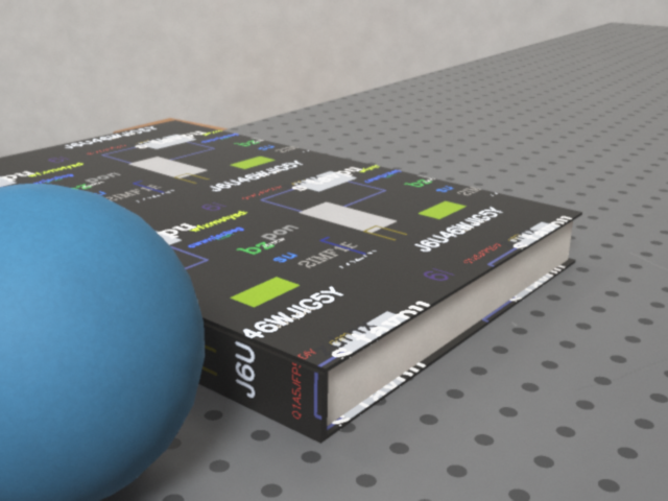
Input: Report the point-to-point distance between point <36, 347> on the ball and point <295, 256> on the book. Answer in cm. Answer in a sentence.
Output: It comes to 10.5 centimeters.
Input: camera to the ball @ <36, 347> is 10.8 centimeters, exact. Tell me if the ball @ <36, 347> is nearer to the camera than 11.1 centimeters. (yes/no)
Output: Yes.
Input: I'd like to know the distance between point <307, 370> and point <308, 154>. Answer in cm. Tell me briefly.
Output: Straight line: 14.6 centimeters.
